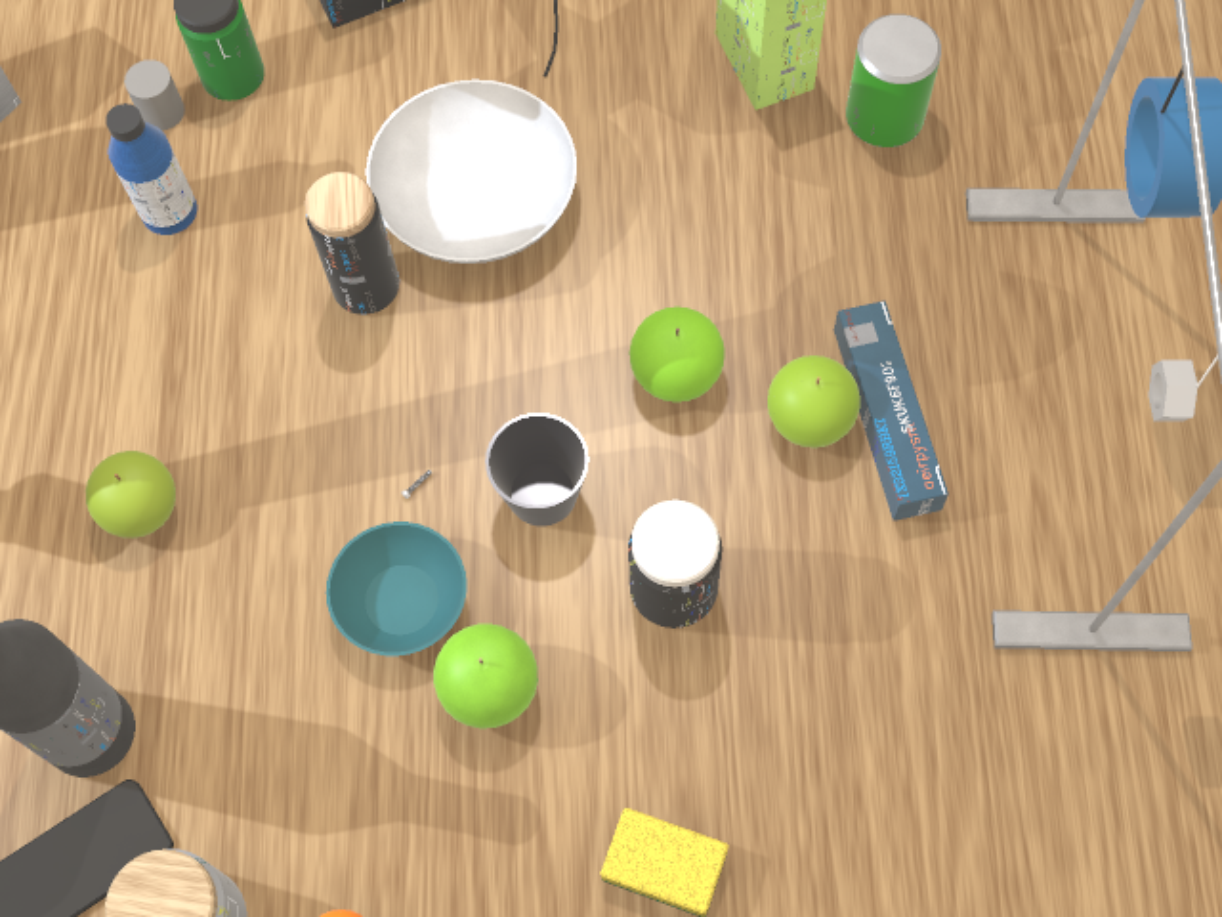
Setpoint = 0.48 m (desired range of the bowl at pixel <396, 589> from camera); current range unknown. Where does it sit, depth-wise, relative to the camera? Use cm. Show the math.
Real size ~ 11.3 cm
Edge pixels: (327, 588), (464, 588)
Size in pixels = 464 - 327 = 137 px
Focal length ~ 1720 px
Depth = focal length * real size / size in pixels = 1720 * 11.3 / 137 = 141.9 cm
